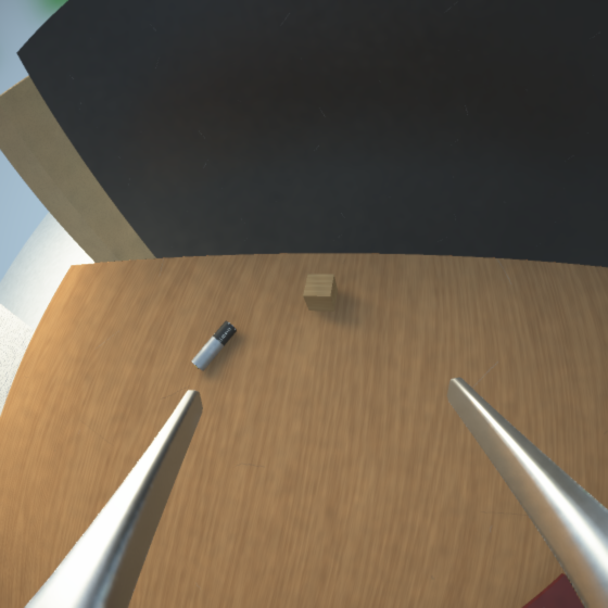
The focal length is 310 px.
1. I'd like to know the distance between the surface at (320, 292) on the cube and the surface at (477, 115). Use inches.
From the surface at (320, 292) on the cube to the surface at (477, 115) it is 12 inches.
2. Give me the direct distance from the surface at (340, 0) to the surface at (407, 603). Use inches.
As the crow flies, the surface at (340, 0) to the surface at (407, 603) is 21 inches.
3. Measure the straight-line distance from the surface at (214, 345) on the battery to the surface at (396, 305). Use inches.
From the surface at (214, 345) on the battery to the surface at (396, 305) it is 7 inches.
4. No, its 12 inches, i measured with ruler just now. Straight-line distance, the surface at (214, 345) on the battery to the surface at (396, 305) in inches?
The vector from the surface at (214, 345) on the battery to the surface at (396, 305) has a length of 12 inches.
